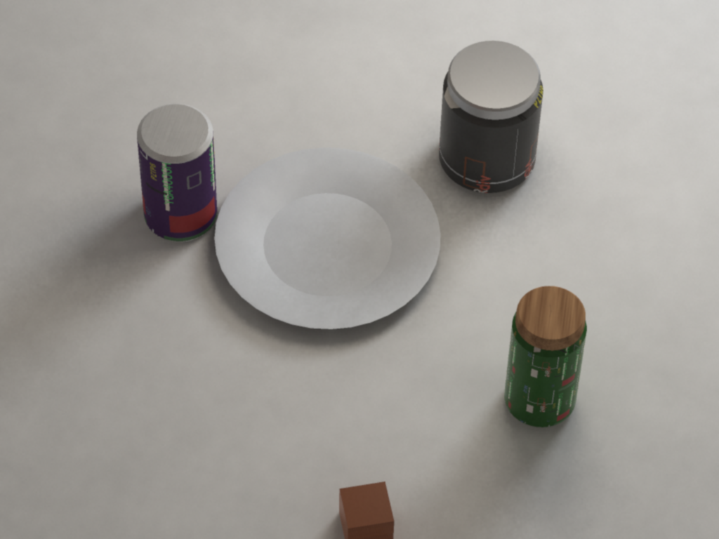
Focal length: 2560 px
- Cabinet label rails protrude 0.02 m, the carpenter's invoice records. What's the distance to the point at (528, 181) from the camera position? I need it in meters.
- 2.34 m
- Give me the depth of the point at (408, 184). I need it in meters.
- 2.32 m
